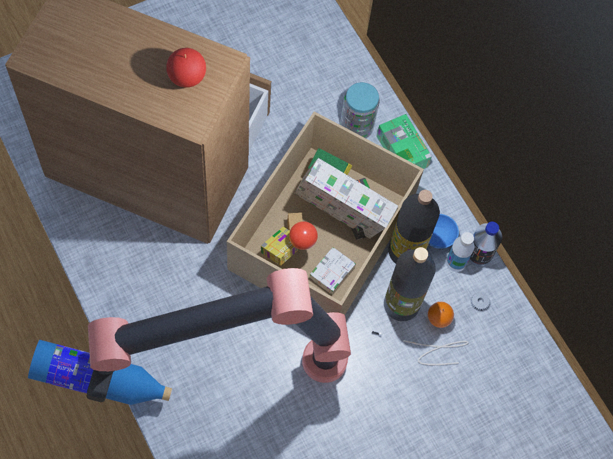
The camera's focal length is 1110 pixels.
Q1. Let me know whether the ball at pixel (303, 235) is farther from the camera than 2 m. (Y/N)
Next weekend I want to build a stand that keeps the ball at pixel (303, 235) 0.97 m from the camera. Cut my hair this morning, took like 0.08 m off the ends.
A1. Y

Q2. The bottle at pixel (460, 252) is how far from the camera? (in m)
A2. 2.6

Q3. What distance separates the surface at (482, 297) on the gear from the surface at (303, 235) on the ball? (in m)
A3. 0.47

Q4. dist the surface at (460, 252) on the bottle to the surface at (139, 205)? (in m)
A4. 0.77

